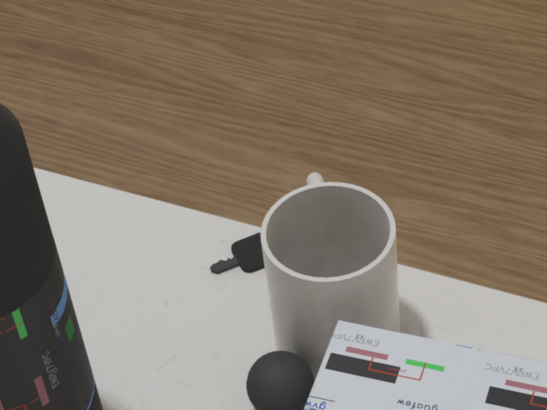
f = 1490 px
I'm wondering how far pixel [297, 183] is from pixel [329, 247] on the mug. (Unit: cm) about 130.9 cm
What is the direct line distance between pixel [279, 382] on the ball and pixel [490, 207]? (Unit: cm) about 133.9 cm
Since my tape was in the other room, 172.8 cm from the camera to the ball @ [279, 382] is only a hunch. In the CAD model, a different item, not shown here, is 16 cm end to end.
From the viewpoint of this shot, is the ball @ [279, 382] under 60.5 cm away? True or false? false
